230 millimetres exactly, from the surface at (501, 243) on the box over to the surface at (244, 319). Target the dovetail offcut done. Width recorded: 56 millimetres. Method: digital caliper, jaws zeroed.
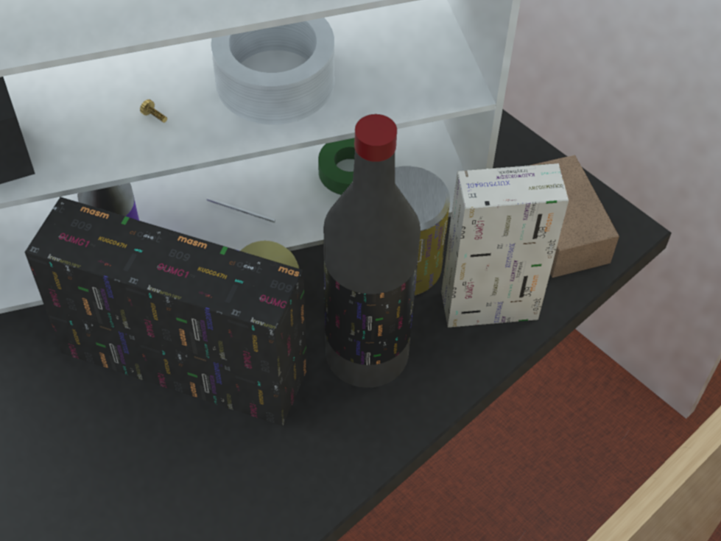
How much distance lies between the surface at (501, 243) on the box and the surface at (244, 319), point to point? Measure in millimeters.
230 mm
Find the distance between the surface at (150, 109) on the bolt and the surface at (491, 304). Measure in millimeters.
About 345 mm
